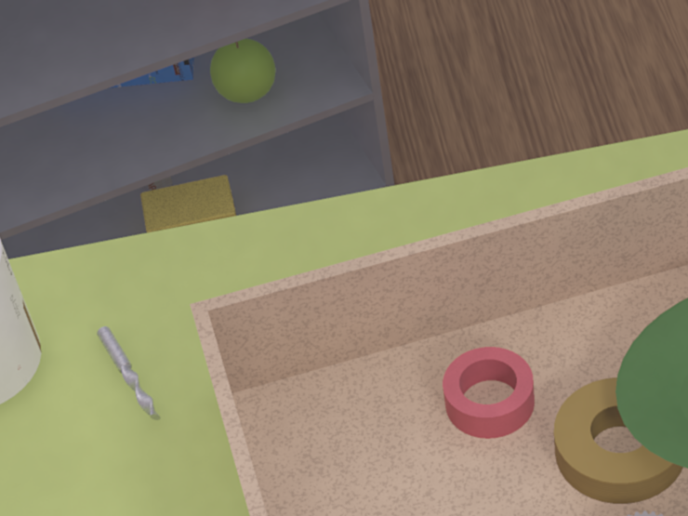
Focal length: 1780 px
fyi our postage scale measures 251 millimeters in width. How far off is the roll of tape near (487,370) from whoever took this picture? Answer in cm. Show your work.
Actual size ≈ 4.9 cm
Endpoints: (443, 392), (534, 392)
Size in pixels = 534 − 443 = 91 px
Depth = focal length × actual size ÷ size in pixels = 1780 × 4.9 ÷ 91 = 95.8 cm
